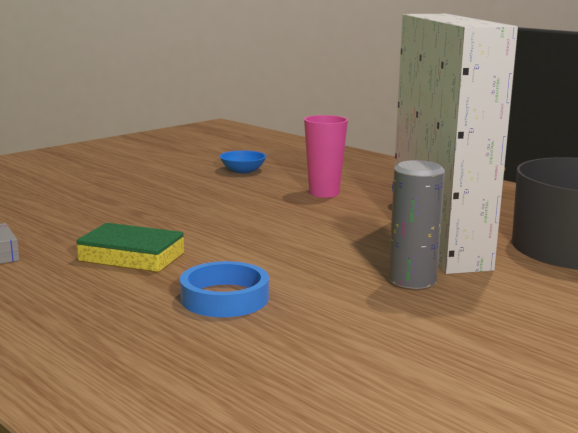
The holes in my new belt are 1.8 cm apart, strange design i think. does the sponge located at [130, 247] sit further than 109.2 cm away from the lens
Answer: no
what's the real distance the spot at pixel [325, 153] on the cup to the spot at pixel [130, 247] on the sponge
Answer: 37.5 cm
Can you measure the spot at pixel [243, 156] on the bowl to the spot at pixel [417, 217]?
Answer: 58.4 cm
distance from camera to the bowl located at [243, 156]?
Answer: 137.2 cm
